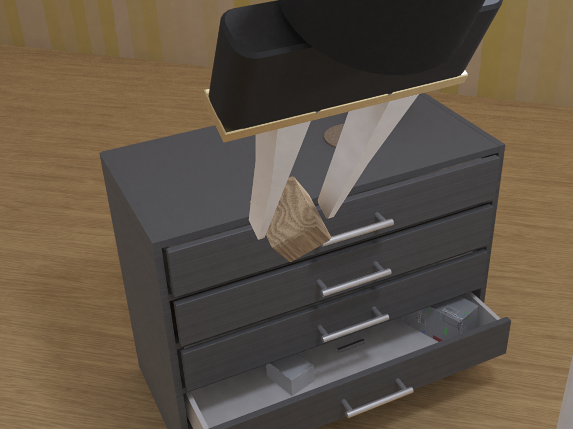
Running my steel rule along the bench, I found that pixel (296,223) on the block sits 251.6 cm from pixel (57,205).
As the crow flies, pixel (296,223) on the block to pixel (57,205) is 251.6 cm.
